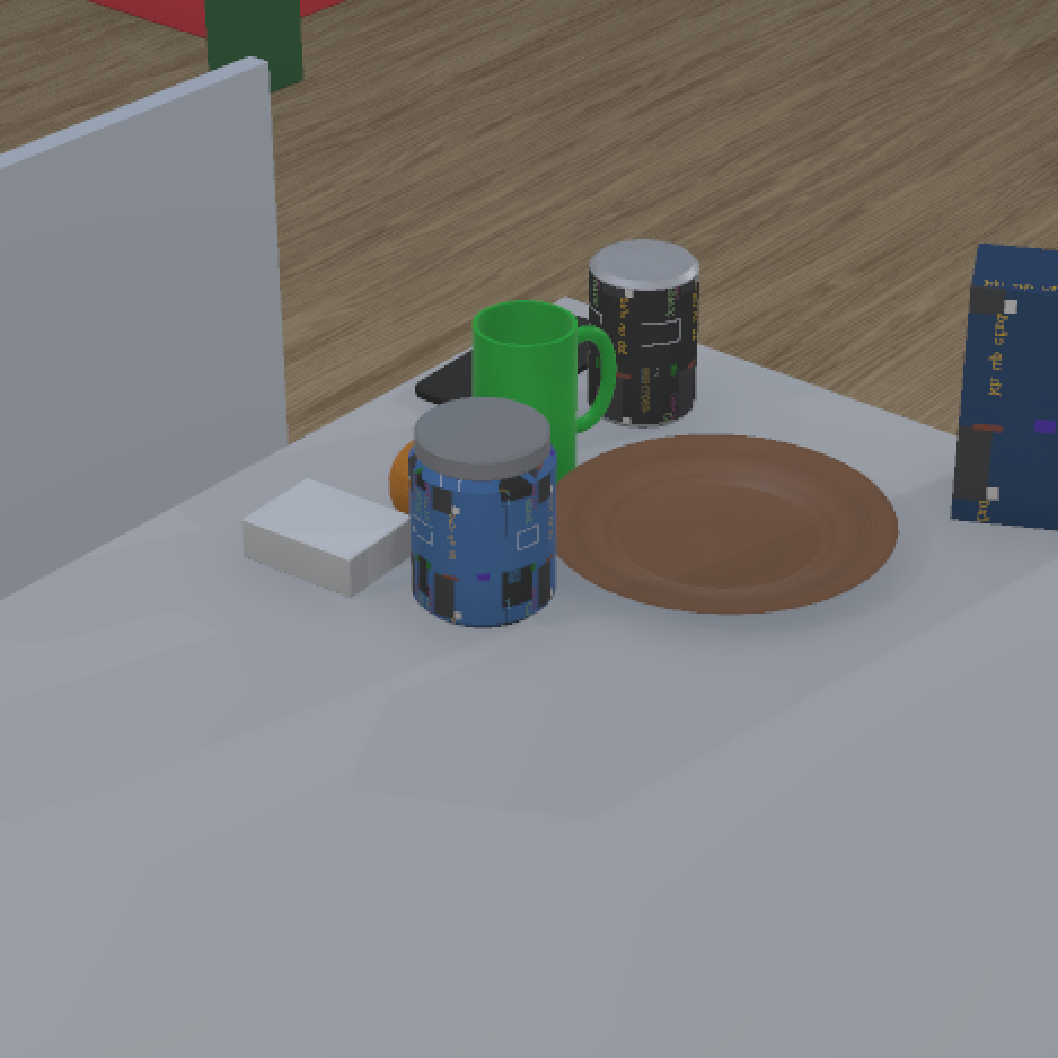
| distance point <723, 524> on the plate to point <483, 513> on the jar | 0.21 metres |
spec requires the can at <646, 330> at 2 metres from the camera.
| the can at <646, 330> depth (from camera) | 1.83 metres |
